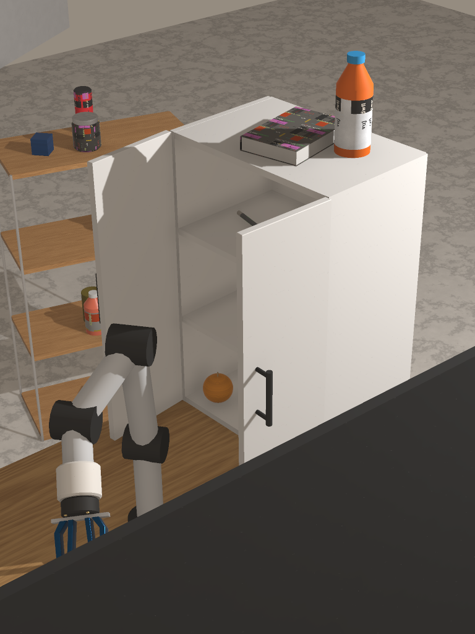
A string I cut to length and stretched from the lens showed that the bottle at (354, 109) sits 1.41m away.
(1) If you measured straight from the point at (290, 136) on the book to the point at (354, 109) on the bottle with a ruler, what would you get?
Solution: 0.09m.
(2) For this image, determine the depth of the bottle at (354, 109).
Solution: 1.41m.
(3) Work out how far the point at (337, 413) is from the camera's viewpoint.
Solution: 1.53m.
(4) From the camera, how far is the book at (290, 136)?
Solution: 1.45m.
